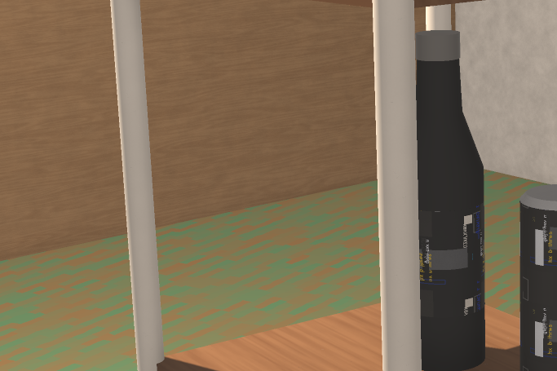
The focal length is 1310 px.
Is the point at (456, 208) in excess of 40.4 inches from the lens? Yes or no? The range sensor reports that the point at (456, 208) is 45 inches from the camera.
Yes

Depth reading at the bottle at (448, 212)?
The depth is 45 inches.

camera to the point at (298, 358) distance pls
48.4 inches.

